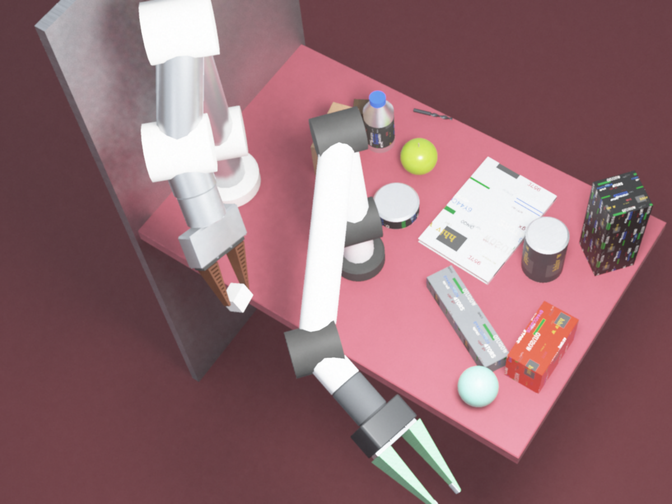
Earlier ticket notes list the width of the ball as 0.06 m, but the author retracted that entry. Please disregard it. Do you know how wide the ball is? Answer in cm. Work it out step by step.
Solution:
Distance from the camera: about 180.5 cm
Opposite edges: (463, 371), (492, 400)
Apparent span = sqrt((492 - 463)^2 + (400 - 371)^2) = 41 px
Focal length: about 1110 px
Physical span = distance from the camera * apparent span / focal length = 180.5 * 41 / 1110 = 6.7 cm
